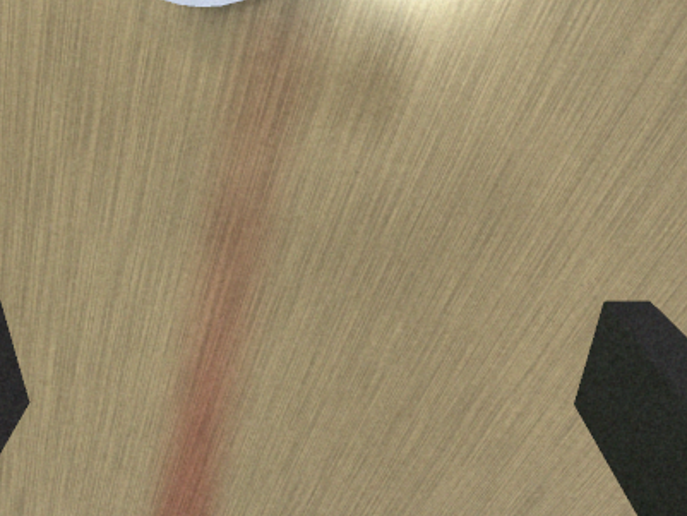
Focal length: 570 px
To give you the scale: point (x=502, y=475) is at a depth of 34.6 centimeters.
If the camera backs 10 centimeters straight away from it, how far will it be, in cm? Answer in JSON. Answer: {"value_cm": 44.6}
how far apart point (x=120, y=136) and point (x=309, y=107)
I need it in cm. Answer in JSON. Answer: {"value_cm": 7.5}
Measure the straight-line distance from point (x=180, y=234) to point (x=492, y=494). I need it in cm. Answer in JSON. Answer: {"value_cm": 24.4}
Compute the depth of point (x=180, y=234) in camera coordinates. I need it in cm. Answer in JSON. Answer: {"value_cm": 24.3}
